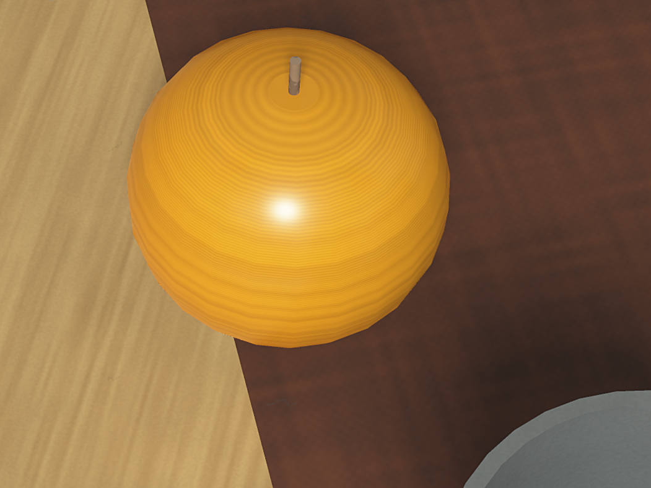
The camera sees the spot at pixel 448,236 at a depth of 41 cm.
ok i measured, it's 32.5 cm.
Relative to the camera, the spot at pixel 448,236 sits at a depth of 32.5 cm.
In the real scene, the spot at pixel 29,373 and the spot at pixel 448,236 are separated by 9.1 cm, point to point.
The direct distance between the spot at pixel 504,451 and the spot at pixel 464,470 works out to 8.6 cm.
